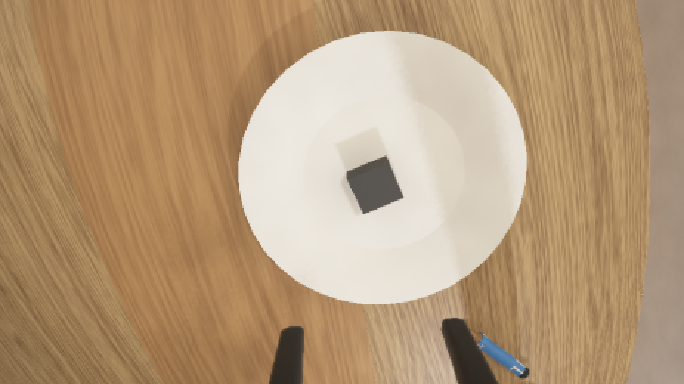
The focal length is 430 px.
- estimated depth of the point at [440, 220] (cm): 31.2
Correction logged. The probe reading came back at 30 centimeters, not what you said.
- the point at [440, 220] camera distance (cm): 30
